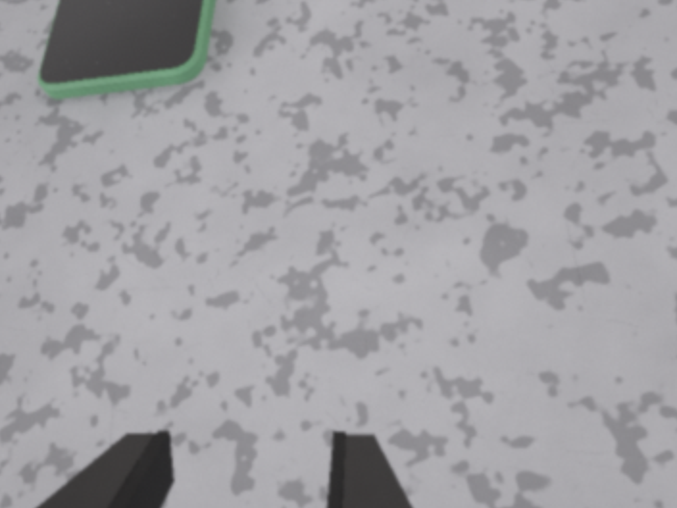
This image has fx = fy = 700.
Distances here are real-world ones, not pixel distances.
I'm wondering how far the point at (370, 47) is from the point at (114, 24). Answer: roughly 10.9 cm
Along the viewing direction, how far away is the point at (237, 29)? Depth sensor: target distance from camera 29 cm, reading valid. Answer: 29 cm
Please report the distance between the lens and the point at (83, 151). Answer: roughly 27.9 cm
